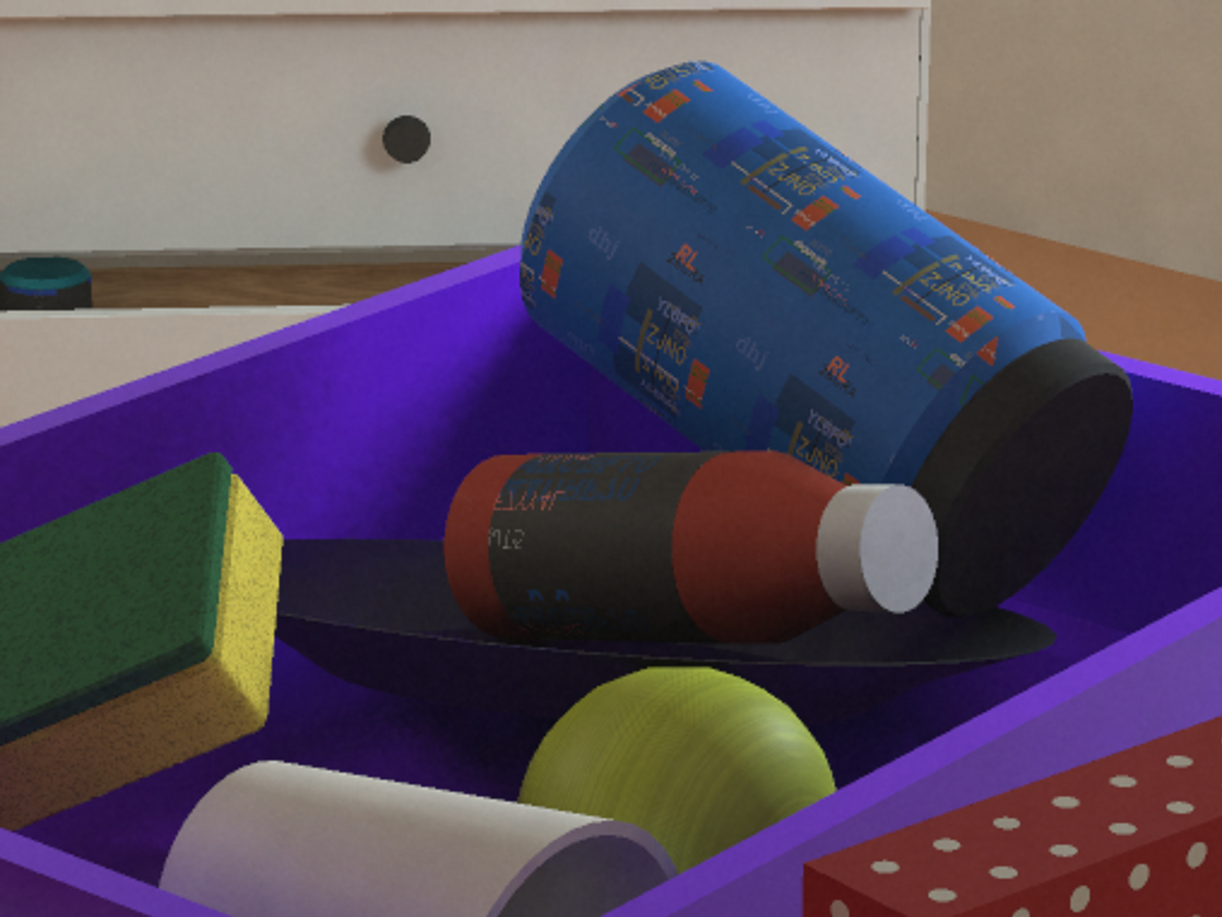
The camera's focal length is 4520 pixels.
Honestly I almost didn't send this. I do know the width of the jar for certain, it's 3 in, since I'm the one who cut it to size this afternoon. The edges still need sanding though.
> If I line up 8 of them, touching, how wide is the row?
24 in.
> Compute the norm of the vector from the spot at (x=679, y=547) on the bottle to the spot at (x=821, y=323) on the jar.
2.9 in.
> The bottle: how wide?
1.8 in.
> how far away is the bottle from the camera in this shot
42.4 in.
